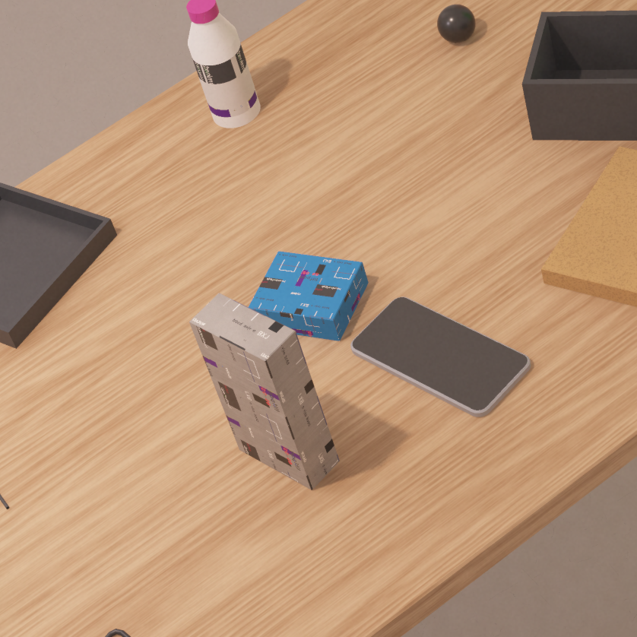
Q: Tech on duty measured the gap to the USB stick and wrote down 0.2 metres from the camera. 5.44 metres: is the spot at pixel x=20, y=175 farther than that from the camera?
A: no
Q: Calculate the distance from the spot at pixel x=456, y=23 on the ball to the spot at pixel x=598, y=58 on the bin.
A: 0.16 metres
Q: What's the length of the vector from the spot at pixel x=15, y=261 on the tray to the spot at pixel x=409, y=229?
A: 0.4 metres
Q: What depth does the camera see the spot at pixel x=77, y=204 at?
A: 2.02 metres
